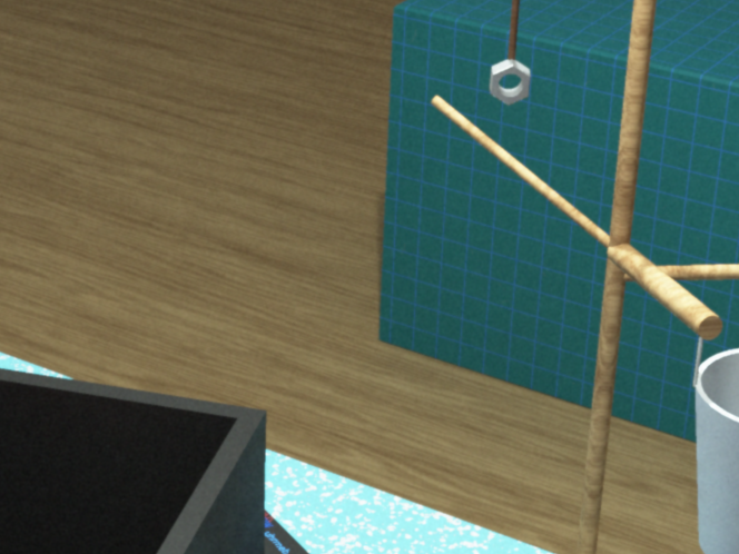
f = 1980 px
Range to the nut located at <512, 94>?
roughly 1020 millimeters
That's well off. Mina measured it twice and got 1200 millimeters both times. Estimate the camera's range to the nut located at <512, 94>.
1200 millimeters
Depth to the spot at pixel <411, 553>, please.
roughly 1556 millimeters
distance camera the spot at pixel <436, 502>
roughly 2994 millimeters
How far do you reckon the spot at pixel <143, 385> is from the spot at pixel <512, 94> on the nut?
roughly 2144 millimeters
